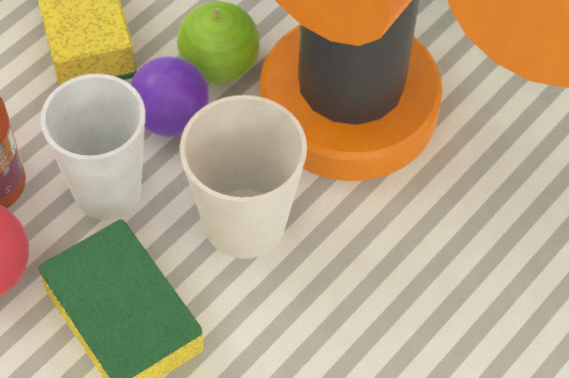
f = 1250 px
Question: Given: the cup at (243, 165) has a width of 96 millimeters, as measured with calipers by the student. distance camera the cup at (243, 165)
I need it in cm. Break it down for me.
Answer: Actual size = 9.6 cm (your figure)
Endpoints: (180, 157), (295, 191)
Size in the image = √((295 - 180)² + (191 - 157)²) = 120 px
Depth = focal length · actual size / size in the image = 1250 · 9.6 / 120 = 100.0 cm
